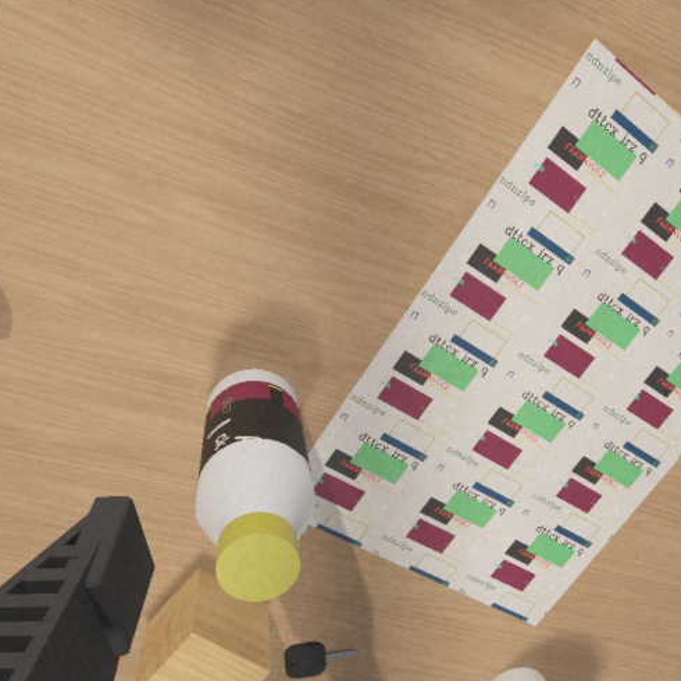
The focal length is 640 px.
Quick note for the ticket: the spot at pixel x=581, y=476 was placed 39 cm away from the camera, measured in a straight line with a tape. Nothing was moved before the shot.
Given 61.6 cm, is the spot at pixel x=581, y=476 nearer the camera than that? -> yes
